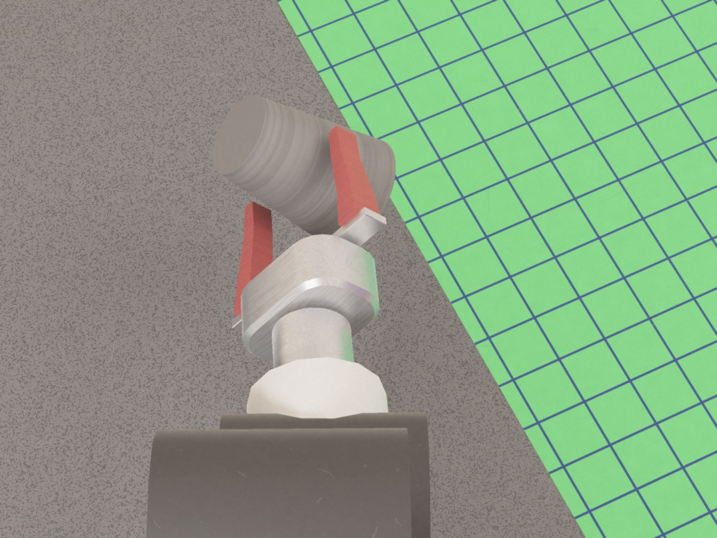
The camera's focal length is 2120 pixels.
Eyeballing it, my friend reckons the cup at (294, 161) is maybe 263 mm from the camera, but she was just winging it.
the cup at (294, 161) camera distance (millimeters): 1227
